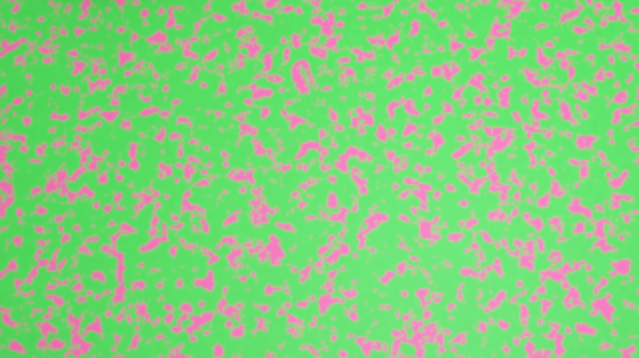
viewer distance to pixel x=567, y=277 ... 0.341 m
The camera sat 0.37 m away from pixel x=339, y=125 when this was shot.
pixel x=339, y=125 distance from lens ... 0.37 m
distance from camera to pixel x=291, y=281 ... 0.347 m
